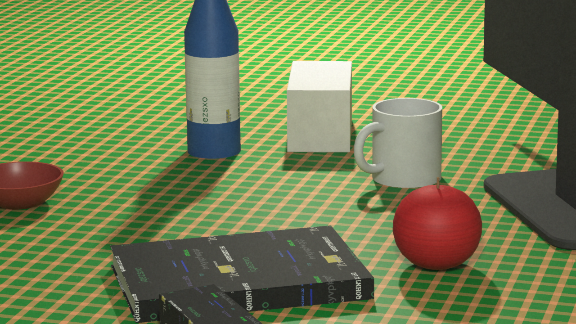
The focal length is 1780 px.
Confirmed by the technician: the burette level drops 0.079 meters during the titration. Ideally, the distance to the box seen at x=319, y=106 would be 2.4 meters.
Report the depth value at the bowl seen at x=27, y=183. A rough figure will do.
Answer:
1.9 meters
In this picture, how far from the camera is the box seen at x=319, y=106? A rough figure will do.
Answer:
2 meters
